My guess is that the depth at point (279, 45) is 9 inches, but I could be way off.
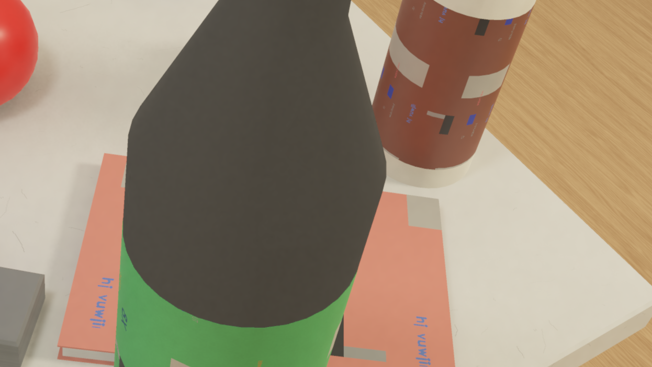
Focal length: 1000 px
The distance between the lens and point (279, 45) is 9.6 inches.
